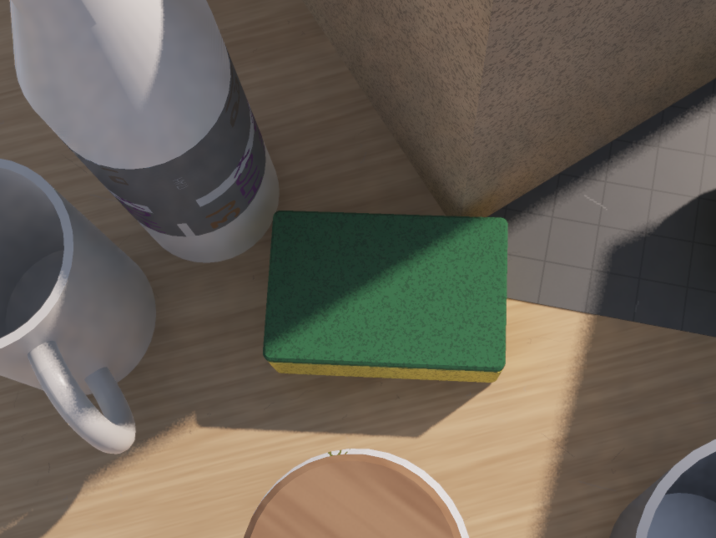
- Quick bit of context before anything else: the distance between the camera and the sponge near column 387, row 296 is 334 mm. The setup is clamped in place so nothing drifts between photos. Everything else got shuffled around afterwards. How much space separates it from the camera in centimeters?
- 33.4 cm
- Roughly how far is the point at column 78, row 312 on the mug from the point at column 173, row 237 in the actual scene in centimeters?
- About 5.7 cm
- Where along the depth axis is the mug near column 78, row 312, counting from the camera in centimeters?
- About 29.5 cm
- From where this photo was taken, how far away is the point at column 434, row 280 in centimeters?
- About 33.4 cm
